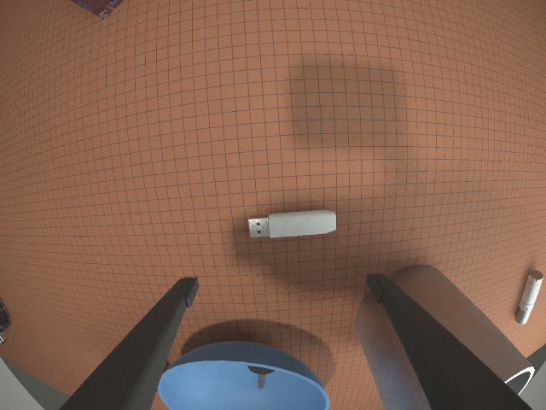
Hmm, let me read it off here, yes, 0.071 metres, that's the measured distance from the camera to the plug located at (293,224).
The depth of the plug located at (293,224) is 0.071 metres.
